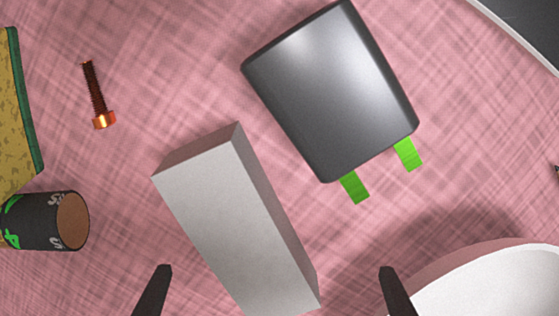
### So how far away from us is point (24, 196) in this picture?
121 mm

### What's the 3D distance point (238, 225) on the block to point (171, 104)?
50 mm

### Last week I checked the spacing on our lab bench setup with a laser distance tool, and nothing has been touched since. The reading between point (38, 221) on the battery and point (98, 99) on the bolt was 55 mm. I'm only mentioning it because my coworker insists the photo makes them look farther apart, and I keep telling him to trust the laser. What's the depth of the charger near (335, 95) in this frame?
93 mm

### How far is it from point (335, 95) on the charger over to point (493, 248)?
84 mm

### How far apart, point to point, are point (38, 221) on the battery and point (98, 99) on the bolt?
55 mm

